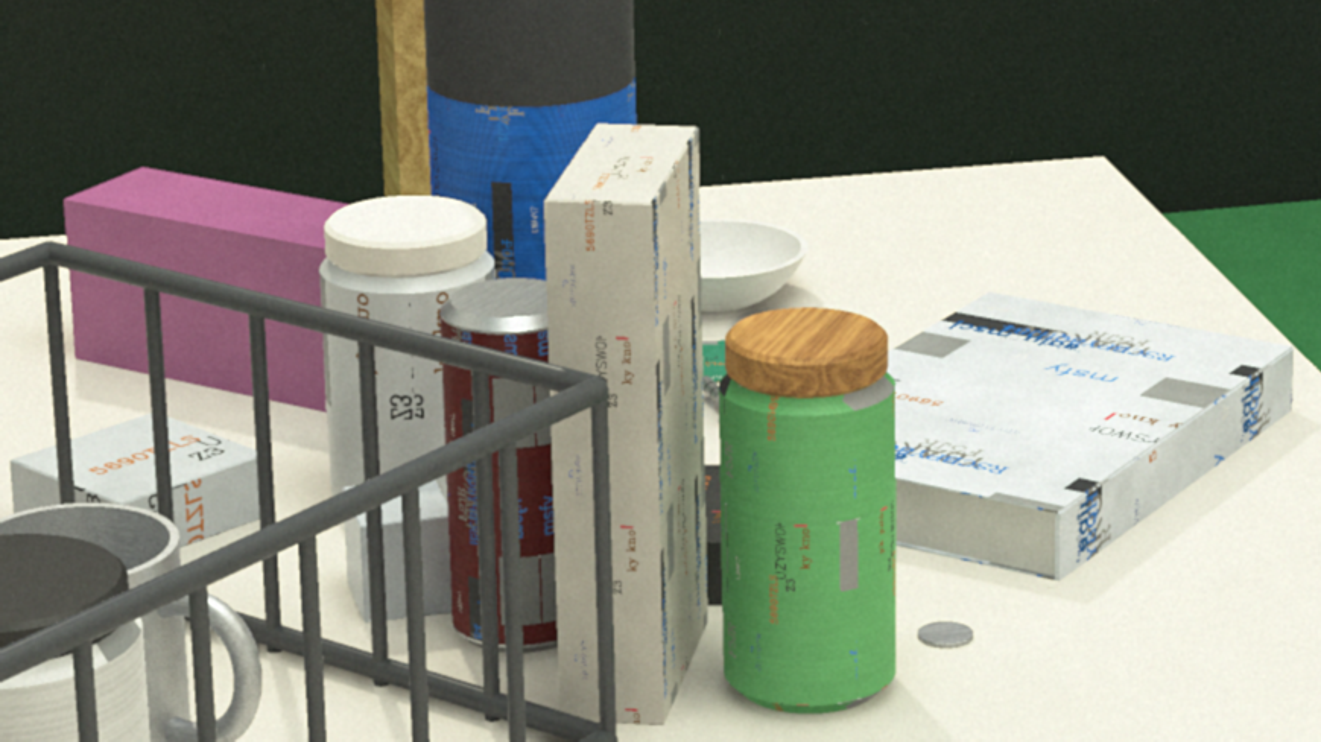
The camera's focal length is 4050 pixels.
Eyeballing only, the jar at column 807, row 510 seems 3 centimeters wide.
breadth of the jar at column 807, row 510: 6 centimeters
